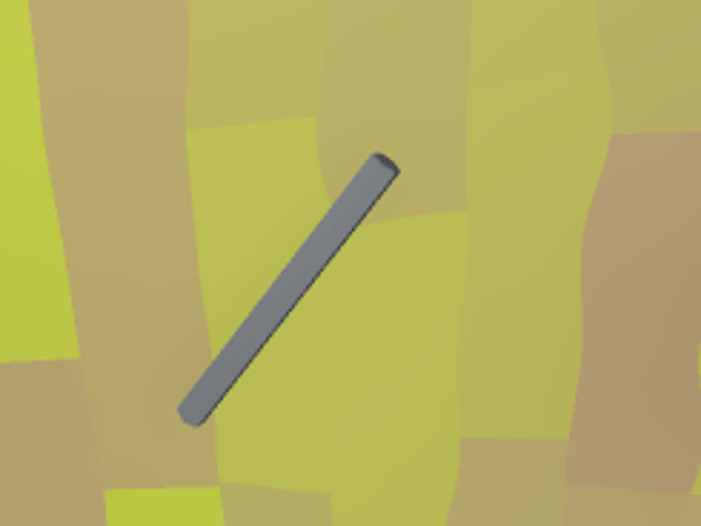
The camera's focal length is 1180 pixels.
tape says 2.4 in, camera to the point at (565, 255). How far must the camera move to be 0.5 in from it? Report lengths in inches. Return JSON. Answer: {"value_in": 1.9}
